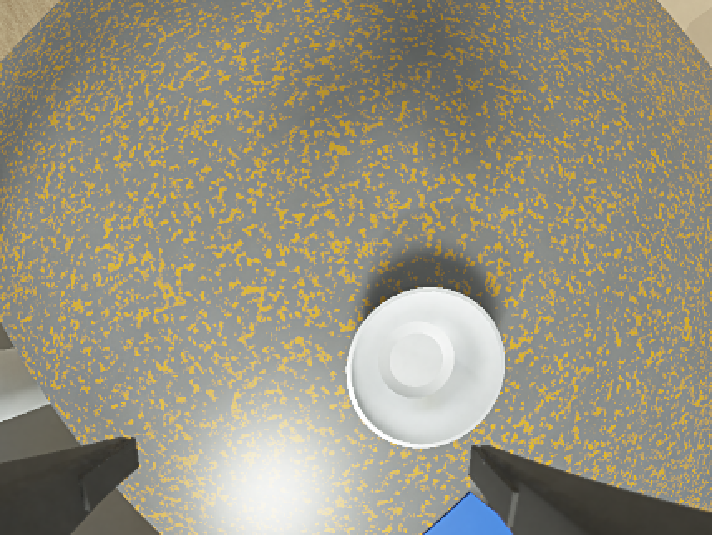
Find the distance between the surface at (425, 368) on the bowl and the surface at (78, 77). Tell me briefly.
roughly 17.6 in
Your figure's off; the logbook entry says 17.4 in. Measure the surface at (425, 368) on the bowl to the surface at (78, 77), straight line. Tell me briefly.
According to the information above, 17.4 in.
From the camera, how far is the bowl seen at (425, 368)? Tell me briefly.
That's 12 in.
